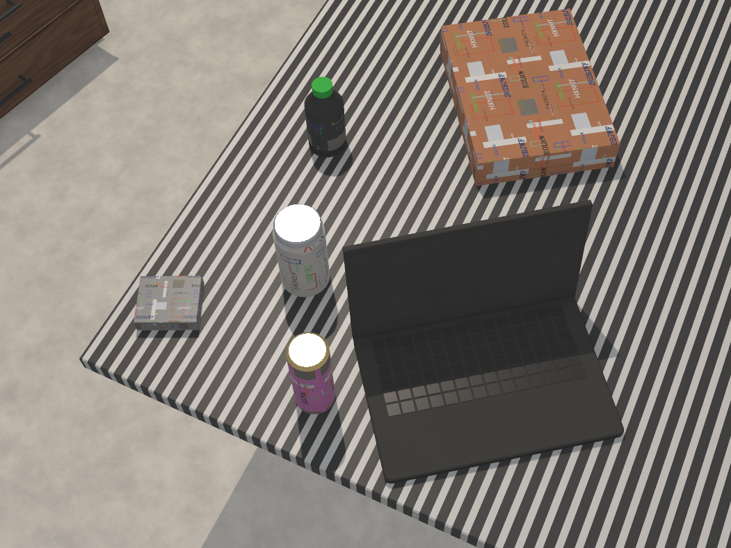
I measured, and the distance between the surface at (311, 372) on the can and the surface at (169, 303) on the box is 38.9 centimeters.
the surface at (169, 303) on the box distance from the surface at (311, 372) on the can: 38.9 centimeters
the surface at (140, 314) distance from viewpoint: 184.1 centimeters
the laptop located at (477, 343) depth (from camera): 180.5 centimeters
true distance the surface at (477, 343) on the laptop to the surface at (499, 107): 52.6 centimeters
